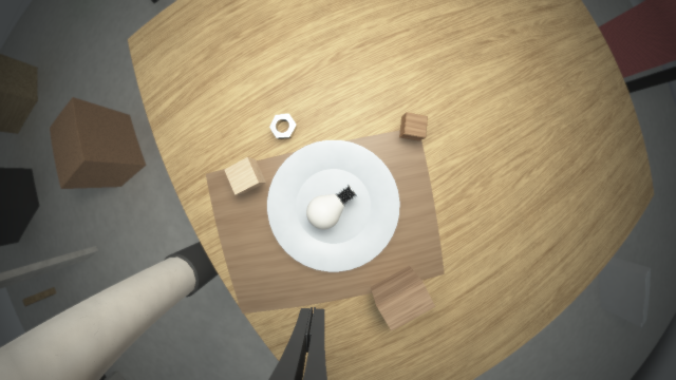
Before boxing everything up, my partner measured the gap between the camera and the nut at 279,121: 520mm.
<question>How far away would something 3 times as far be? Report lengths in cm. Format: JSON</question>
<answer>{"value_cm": 156}</answer>
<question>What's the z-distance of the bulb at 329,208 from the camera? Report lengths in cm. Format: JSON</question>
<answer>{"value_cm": 47.1}</answer>
